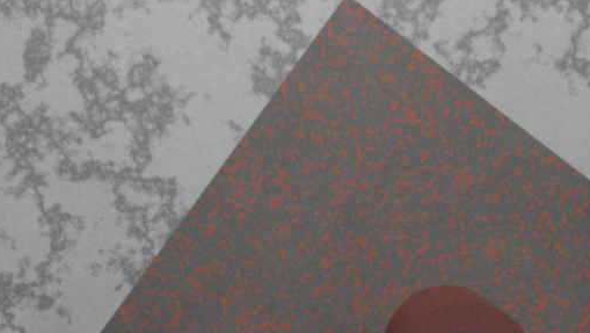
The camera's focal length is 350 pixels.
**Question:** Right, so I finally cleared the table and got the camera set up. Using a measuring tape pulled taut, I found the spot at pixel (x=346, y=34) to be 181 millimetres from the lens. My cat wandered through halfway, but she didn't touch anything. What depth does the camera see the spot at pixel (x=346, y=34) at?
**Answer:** Depth: 181 millimetres.

